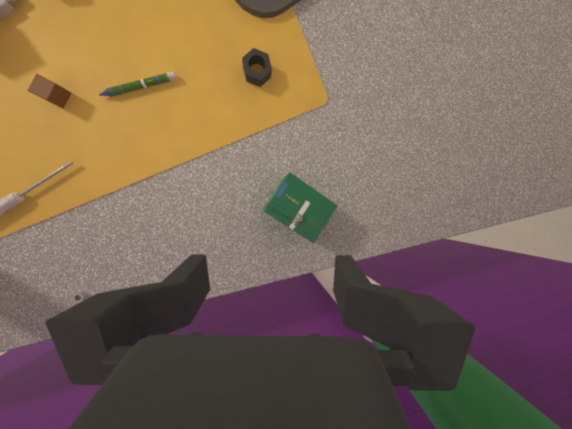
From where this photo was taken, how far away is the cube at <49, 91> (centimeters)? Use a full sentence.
Measured from the camera, the cube at <49, 91> is 26.6 centimetres away.
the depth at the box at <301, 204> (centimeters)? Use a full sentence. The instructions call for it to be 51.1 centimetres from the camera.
The camera is separated from the box at <301, 204> by 29.4 centimetres.
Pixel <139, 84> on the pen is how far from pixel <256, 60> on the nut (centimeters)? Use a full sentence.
Measured in 3D, the distance from pixel <256, 60> on the nut to pixel <139, 84> on the pen is 16.7 centimetres.
